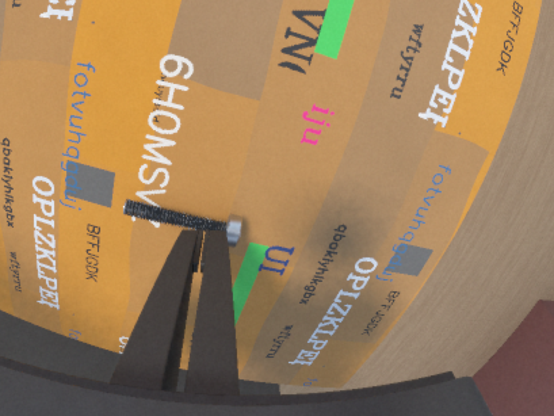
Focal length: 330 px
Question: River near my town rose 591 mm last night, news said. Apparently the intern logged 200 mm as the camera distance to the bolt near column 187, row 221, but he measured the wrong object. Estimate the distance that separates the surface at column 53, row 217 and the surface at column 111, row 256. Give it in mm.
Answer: 38 mm

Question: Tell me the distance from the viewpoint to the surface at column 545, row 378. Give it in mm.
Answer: 1324 mm

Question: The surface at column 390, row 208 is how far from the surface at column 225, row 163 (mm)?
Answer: 85 mm

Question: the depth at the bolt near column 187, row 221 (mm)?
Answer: 144 mm

